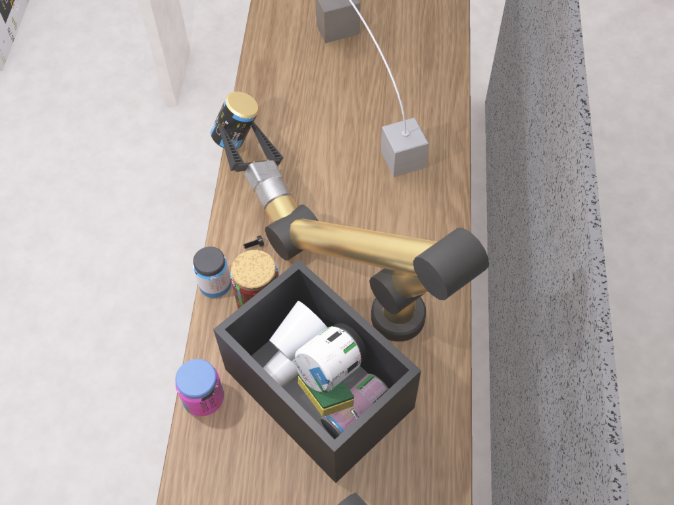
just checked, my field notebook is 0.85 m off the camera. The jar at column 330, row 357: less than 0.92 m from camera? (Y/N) N.
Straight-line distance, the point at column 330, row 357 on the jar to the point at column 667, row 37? Roughly 2.33 m.
